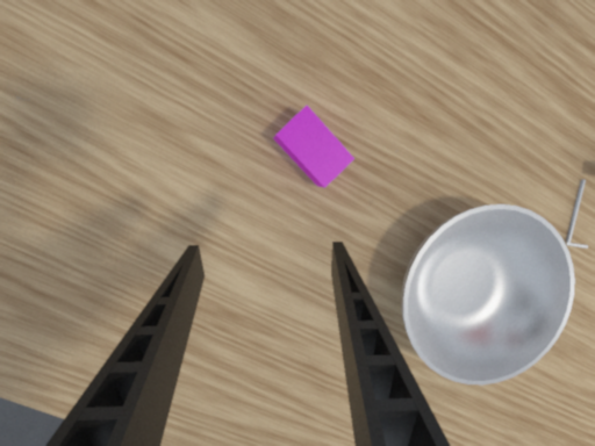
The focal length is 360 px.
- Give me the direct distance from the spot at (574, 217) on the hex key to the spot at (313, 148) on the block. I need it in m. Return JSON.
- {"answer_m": 0.23}
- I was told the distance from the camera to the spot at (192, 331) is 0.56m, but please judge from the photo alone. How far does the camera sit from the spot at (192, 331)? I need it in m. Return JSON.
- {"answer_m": 0.26}
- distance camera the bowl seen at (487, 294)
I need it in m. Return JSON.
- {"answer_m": 0.29}
